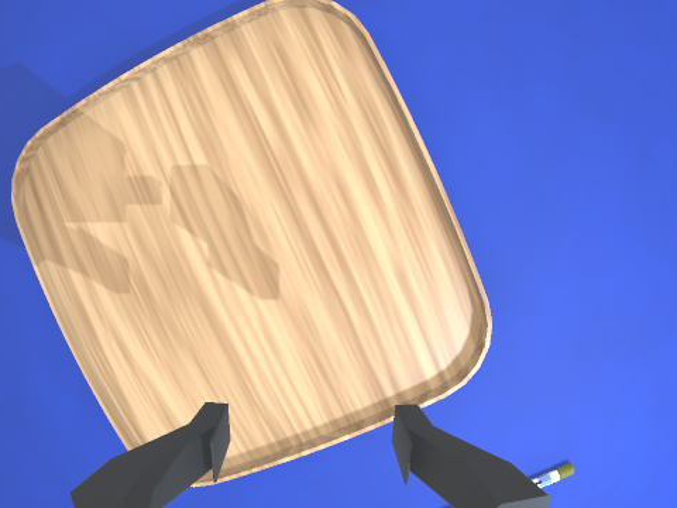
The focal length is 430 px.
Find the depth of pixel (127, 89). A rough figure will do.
approx. 22 cm
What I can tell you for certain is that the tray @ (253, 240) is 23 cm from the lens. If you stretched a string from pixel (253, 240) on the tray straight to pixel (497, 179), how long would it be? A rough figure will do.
approx. 14 cm
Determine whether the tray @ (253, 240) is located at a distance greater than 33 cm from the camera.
no
